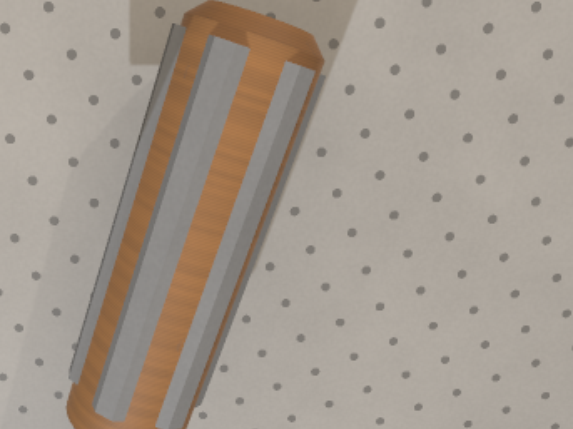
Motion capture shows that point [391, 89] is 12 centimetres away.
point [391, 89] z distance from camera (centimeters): 12
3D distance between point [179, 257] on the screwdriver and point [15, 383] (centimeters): 5.7
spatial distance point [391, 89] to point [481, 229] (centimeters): 3.4
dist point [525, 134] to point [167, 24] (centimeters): 7
